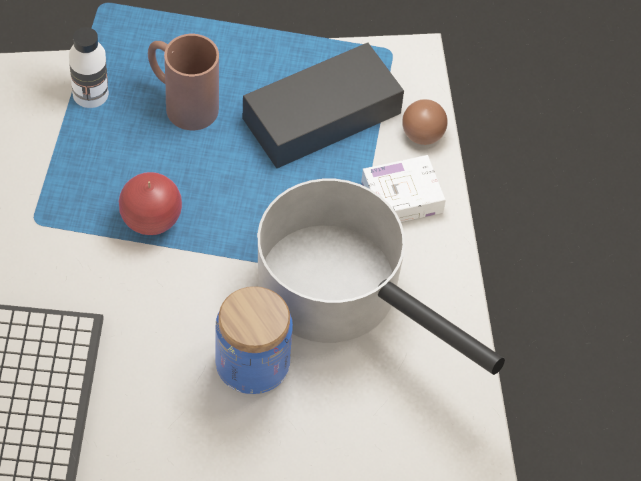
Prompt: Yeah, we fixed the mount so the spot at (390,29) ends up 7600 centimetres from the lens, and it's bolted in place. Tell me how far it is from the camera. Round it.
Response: About 322 centimetres, going by the photo. Is 7600 centimetres a typo?

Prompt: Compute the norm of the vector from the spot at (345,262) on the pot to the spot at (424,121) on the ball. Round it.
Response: ~21 centimetres

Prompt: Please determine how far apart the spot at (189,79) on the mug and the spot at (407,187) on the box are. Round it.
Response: ~29 centimetres

